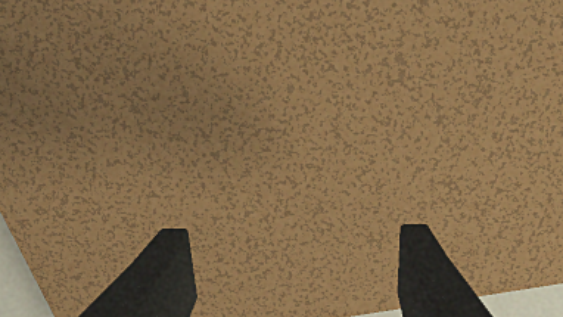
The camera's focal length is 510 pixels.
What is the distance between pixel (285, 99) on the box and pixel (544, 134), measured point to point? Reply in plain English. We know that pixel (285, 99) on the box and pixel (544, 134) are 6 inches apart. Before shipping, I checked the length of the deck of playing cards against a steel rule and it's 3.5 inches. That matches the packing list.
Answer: The straight-line distance between pixel (285, 99) on the box and pixel (544, 134) is 6 inches.
